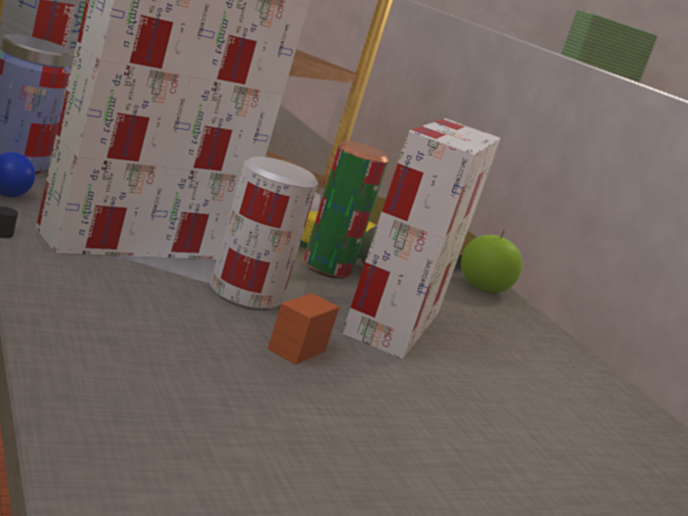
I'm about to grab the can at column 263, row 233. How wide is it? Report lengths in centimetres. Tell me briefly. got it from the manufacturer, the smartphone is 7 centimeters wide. Around 6.4 centimeters, I'd say.
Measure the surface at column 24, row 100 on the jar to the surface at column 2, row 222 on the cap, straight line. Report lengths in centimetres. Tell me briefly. Just about 19.1 centimeters.
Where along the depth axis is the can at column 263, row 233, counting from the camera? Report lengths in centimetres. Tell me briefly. 77.1 centimeters or so.
